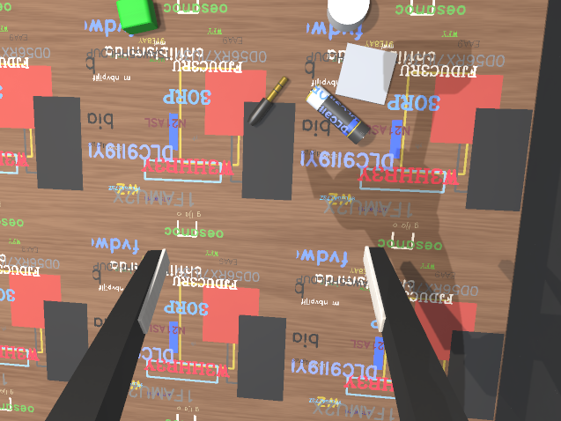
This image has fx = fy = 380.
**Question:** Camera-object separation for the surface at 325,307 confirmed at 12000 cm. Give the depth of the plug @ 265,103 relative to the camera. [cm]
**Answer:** approximately 39.5 cm

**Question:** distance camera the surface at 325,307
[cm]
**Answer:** I think there's been a mix-up: it looks like 43.2 cm, not 12000 cm.

